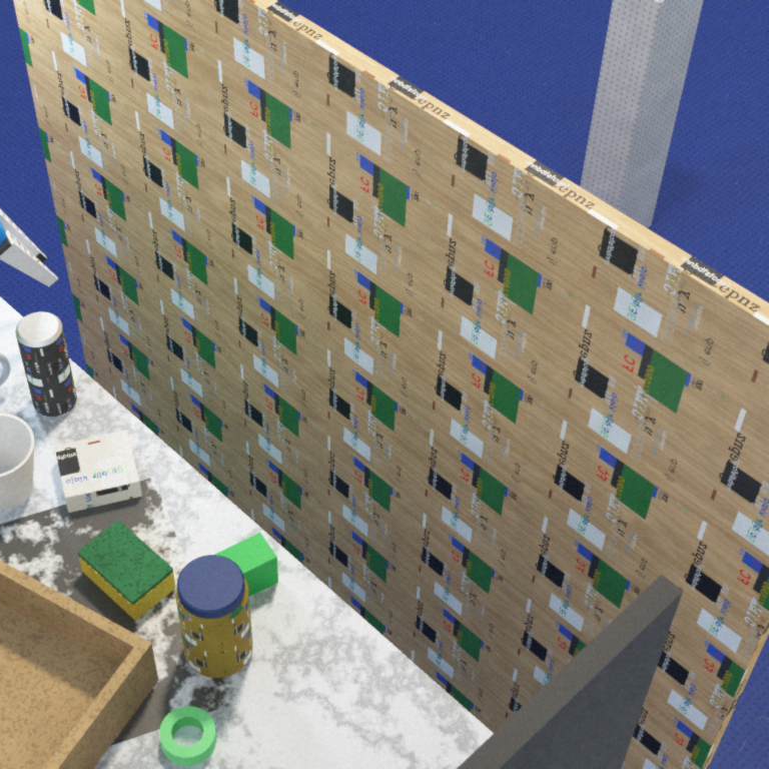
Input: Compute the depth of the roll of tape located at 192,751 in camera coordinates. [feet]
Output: 4.7
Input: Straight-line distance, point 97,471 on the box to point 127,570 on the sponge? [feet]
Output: 0.5
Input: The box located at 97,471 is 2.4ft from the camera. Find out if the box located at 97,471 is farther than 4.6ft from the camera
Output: Nope
